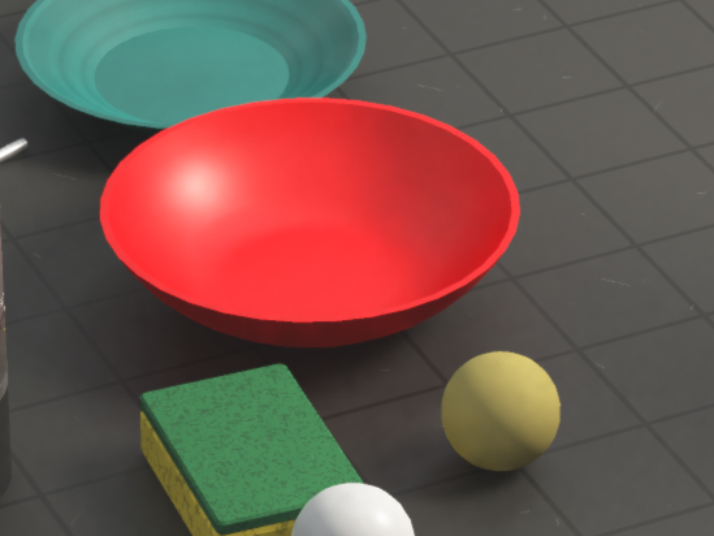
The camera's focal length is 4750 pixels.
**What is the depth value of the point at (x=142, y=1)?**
1.97 m

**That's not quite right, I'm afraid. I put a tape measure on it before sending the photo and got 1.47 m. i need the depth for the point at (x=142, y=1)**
1.47 m

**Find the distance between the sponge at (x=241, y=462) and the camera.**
1.24 m

